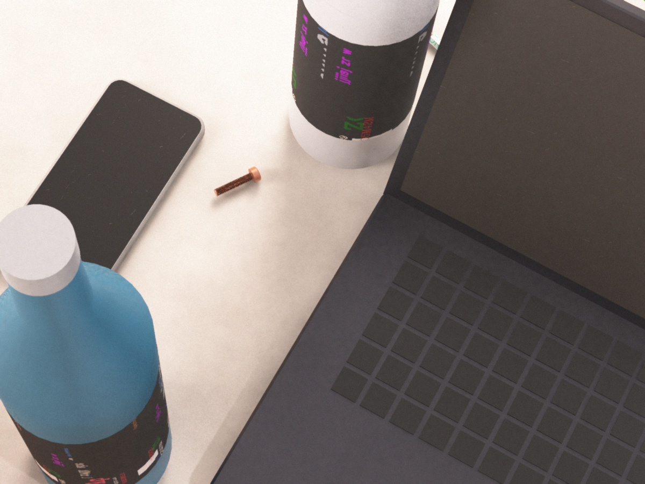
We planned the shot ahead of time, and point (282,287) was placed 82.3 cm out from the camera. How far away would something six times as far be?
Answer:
493.8 cm.
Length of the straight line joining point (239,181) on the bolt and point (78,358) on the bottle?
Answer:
29.1 cm.
